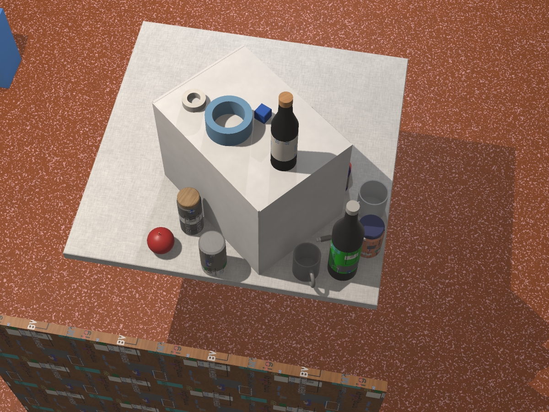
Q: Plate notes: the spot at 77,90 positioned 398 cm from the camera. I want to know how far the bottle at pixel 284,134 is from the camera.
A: roughly 218 cm
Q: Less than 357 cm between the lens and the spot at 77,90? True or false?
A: false
